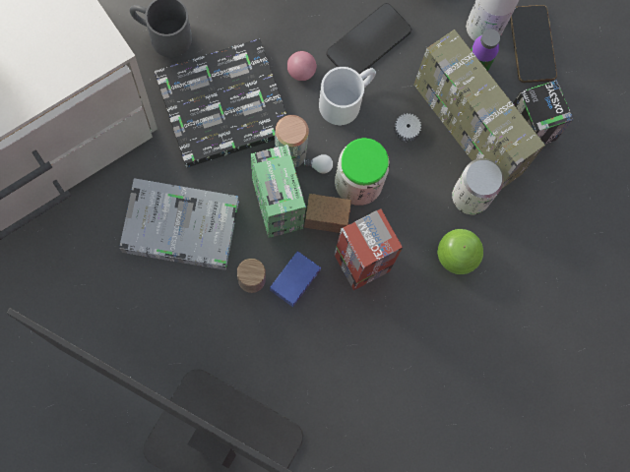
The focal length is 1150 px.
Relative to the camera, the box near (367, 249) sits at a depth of 1.73m.
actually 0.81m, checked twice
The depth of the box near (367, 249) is 0.81m.
